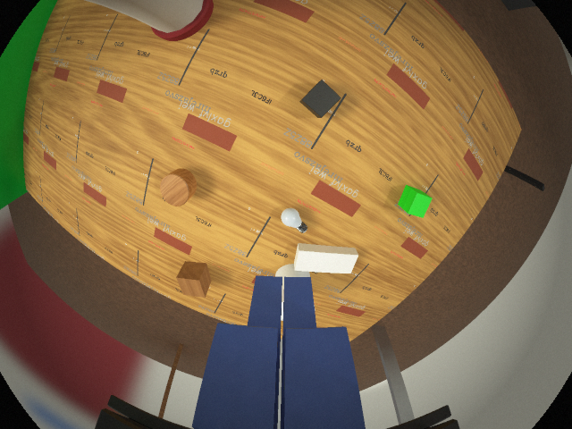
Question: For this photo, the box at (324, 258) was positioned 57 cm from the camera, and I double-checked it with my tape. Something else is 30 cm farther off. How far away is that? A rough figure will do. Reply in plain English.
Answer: It works out to 87 cm.

